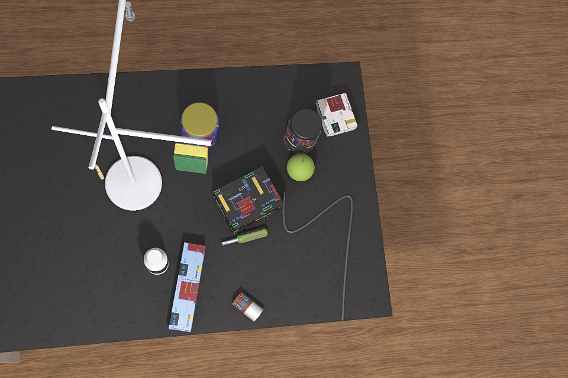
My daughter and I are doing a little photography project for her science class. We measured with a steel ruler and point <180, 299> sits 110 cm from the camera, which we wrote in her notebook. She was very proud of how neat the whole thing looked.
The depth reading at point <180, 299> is 110 cm.
